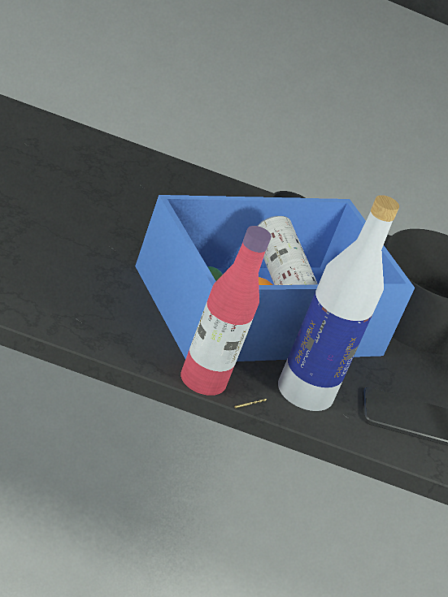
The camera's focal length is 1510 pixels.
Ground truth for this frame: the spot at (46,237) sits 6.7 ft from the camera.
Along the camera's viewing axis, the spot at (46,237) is 6.7 ft out.
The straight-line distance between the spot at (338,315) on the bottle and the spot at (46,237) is 1.5 ft.
